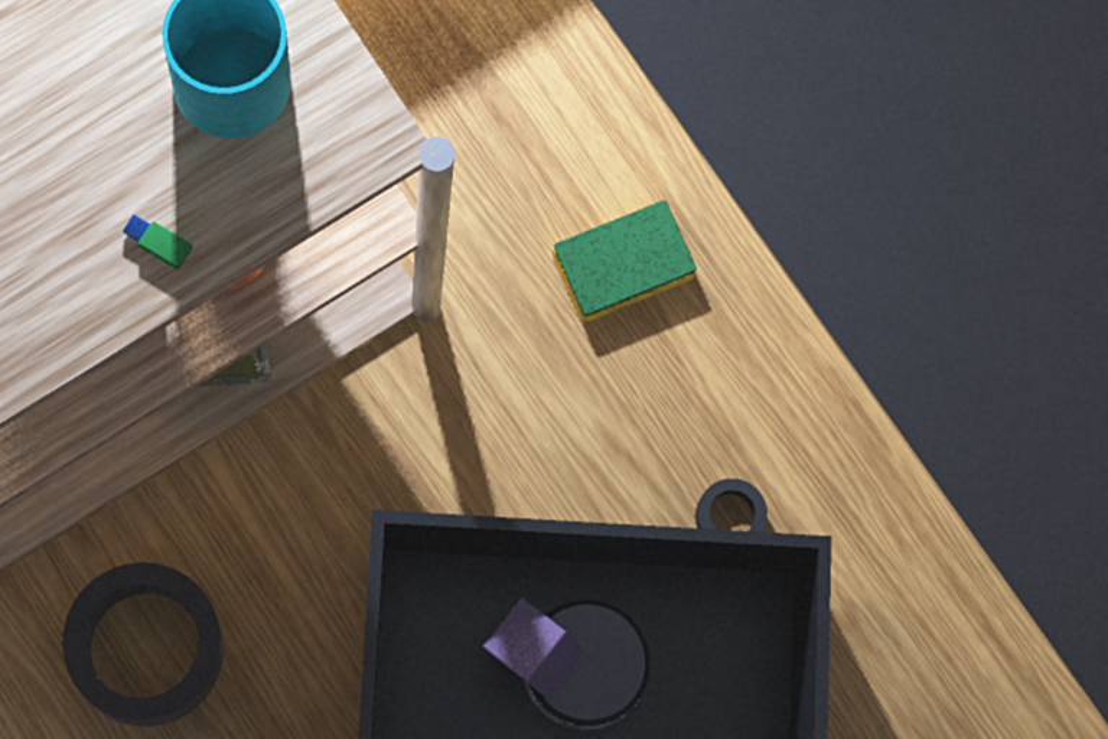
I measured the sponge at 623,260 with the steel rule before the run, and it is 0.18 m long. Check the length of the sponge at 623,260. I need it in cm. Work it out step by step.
Actual size = 18.0 cm (from the question)
So the length is 18.0 cm.
